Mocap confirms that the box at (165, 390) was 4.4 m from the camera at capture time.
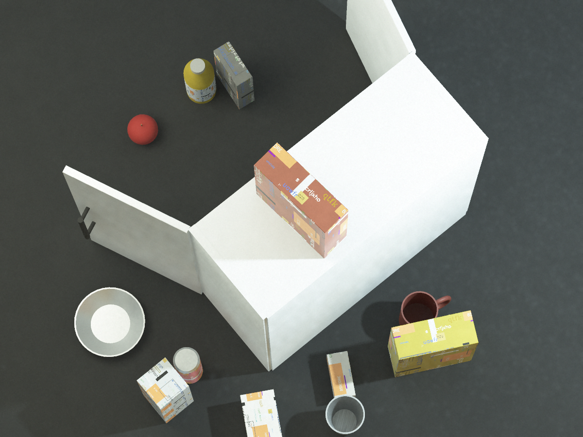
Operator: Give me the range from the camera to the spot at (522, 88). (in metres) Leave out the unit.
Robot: 4.74
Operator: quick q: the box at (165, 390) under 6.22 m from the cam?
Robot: yes
